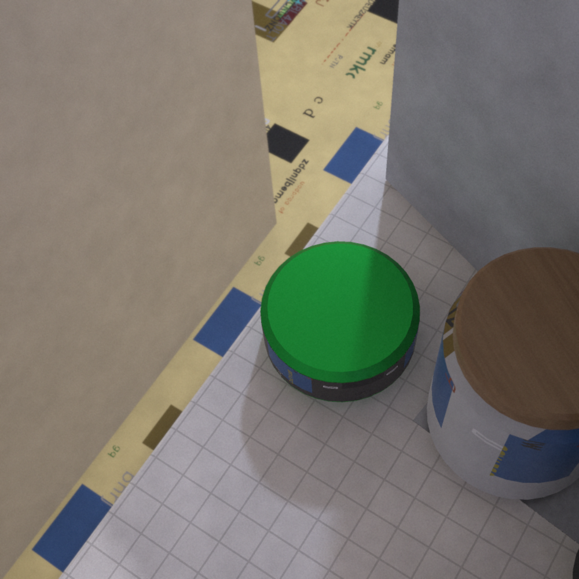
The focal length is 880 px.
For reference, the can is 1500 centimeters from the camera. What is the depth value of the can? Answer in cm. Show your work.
1500 centimeters can't be right, so I'll go by the picture.
Physical span: about 8.3 cm
Edges: (261, 321), (418, 321)
Apparent span = 418 - 261 = 157 px
Depth = focal length * physical span / apparent span = 880 * 8.3 / 157 = 46.5 cm
